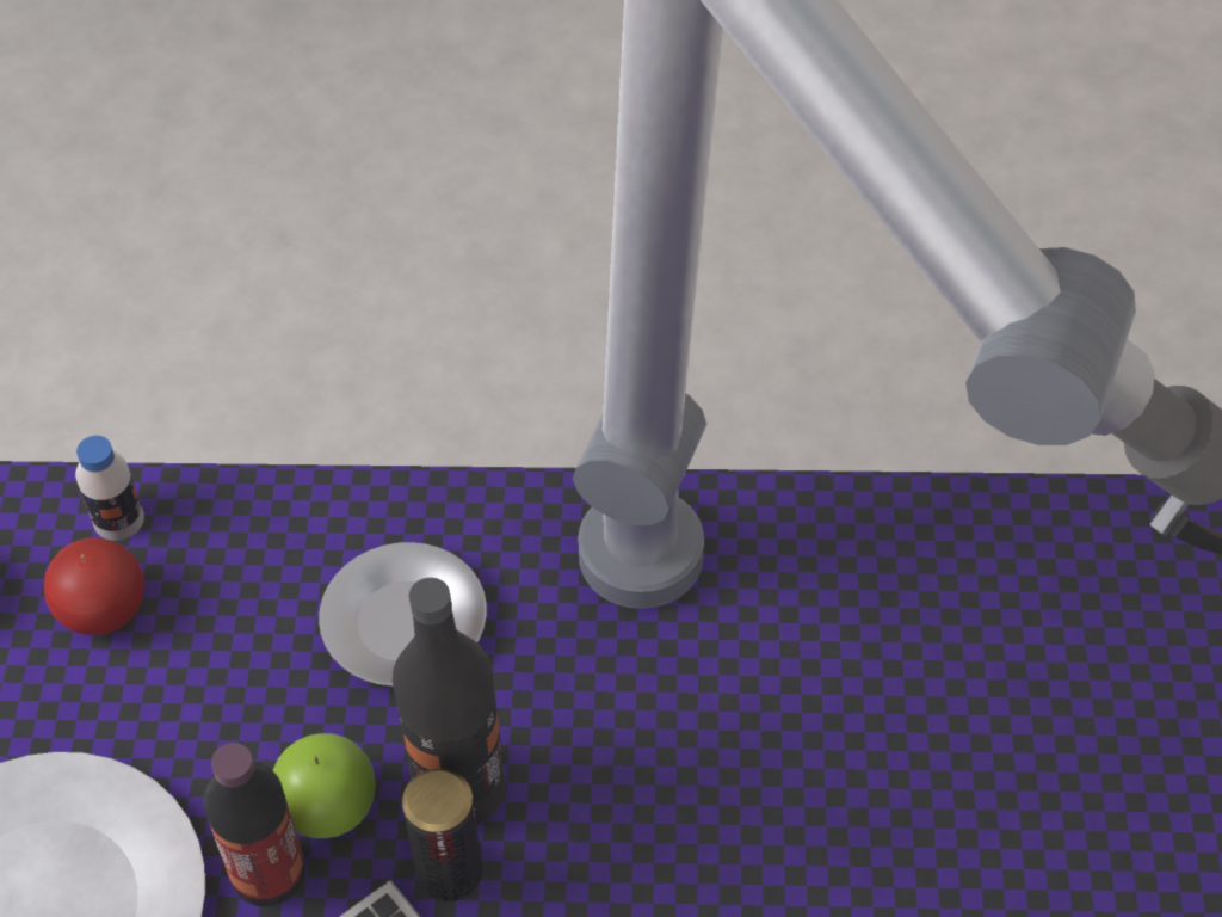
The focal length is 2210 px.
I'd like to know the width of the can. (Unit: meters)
0.05 m.
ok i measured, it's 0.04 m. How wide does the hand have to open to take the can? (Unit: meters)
0.04 m.
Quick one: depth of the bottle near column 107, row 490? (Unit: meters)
1.5 m.
